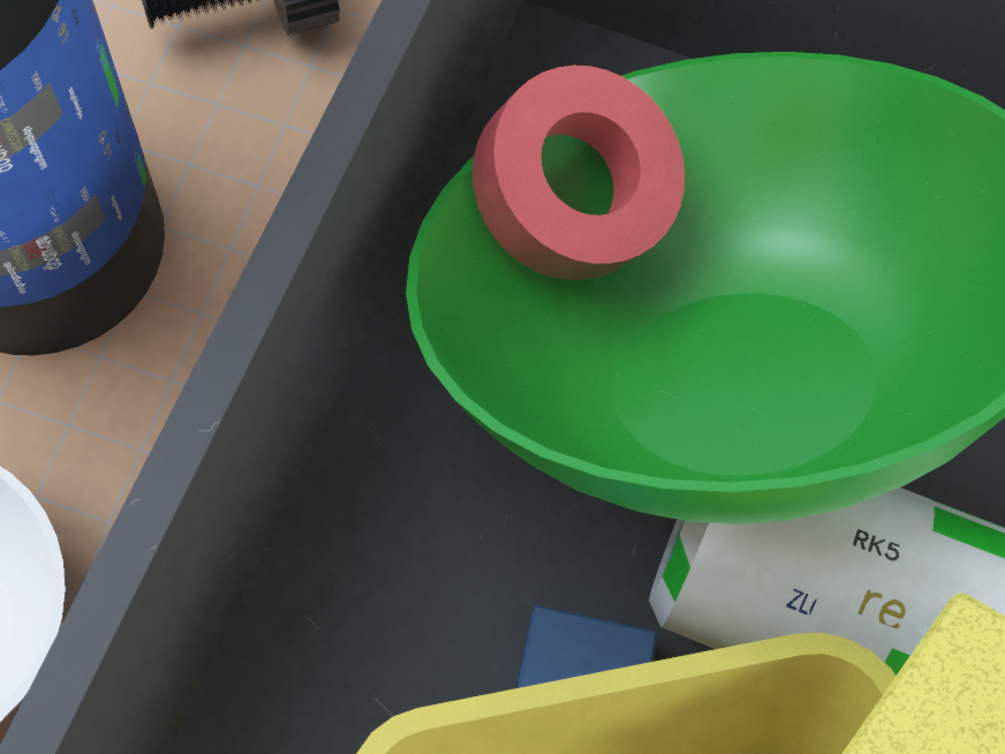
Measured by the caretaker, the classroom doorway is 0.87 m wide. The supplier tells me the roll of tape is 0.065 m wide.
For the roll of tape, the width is 0.065 m.
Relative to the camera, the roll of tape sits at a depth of 0.464 m.
